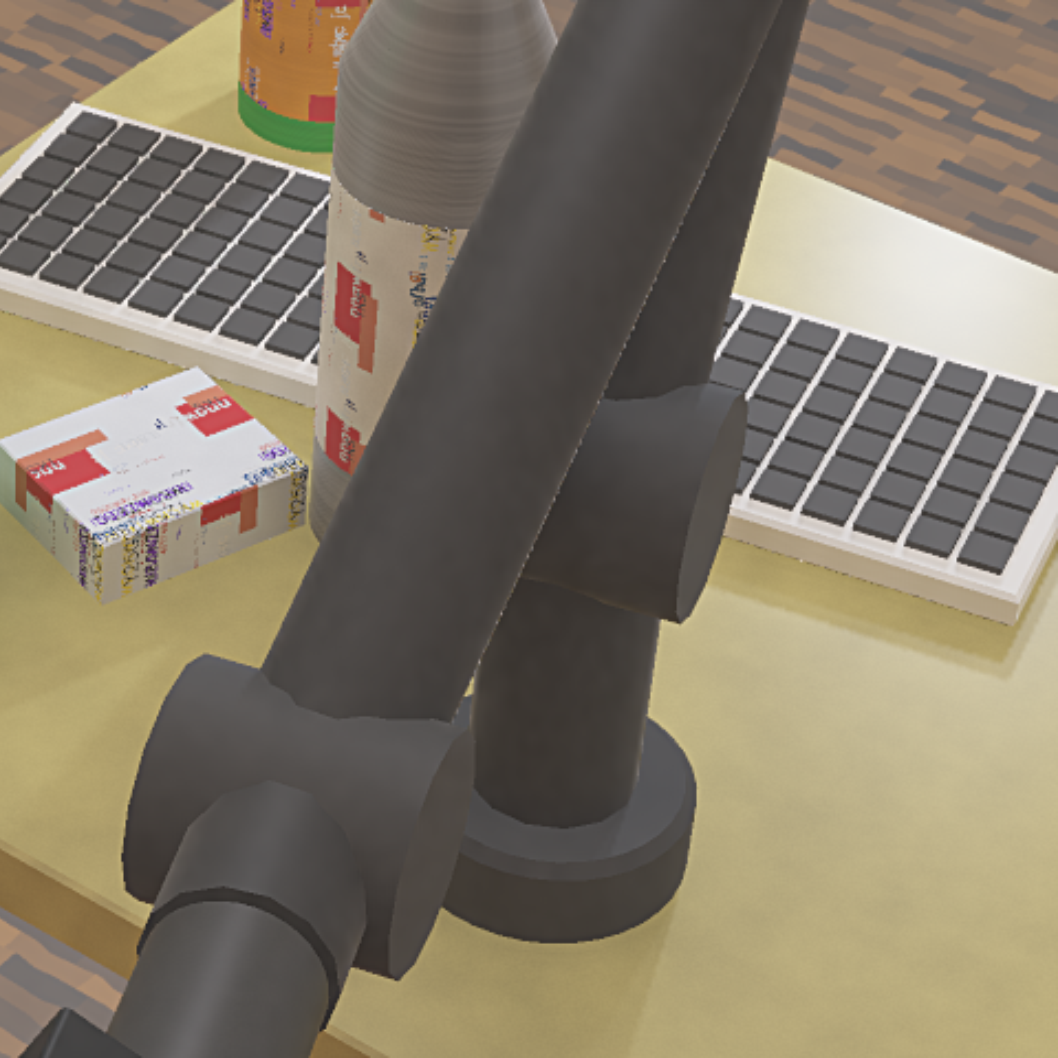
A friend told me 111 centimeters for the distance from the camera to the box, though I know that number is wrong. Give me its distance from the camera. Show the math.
True size ≈ 9.3 cm
Edges: (30, 530), (272, 435)
Apparent size = sqrt((272 - 30)^2 + (530 - 435)^2) = 260 px
Focal length ≈ 3780 px
Distance from the camera = focal length * true size / apparent size = 3780 * 9.3 / 260 = 135.2 cm
